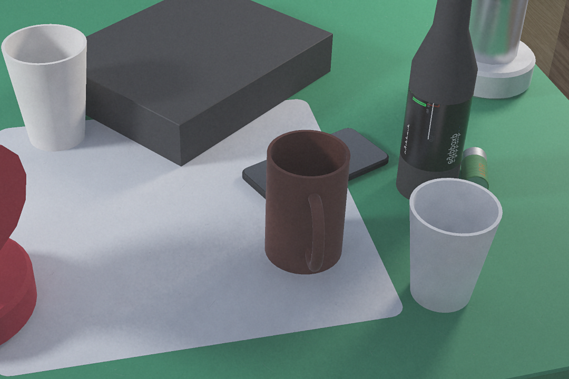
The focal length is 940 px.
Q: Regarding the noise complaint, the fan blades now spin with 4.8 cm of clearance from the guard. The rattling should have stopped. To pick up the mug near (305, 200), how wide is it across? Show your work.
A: Distance ≈ 79.8 cm
Edge pixels: (265, 201), (345, 203)
Span in the image = sqrt((345 - 265)^2 + (203 - 201)^2) = 80 px
True span = distance * span in the image / focal length = 79.8 * 80 / 940 = 6.8 cm
